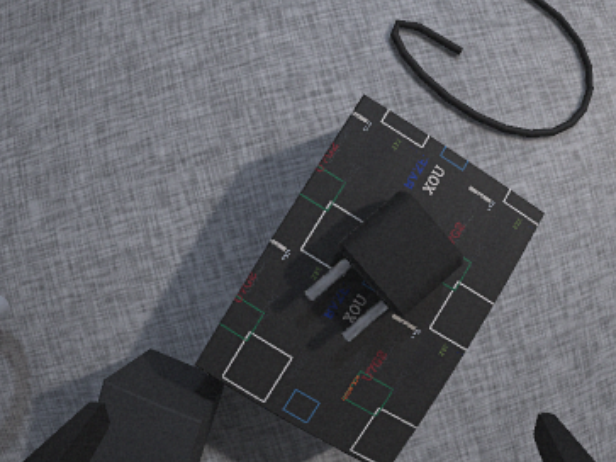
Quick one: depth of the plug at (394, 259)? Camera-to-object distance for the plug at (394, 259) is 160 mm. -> 160 mm
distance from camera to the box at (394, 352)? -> Approx. 181 mm
